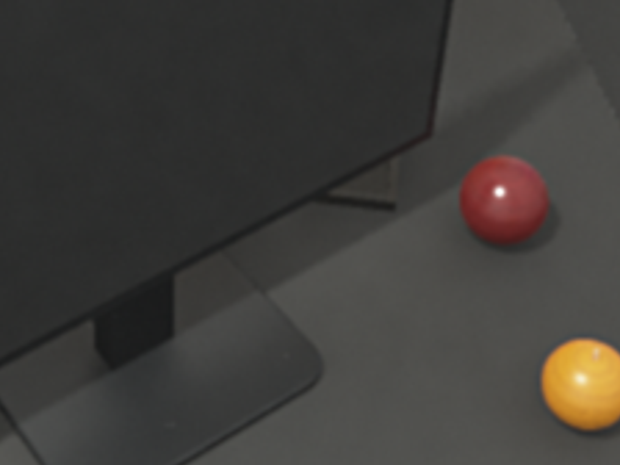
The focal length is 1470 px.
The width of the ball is 2.6 in.
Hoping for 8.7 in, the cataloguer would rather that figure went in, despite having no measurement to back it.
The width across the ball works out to 2.6 in.
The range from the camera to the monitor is 35.8 in.
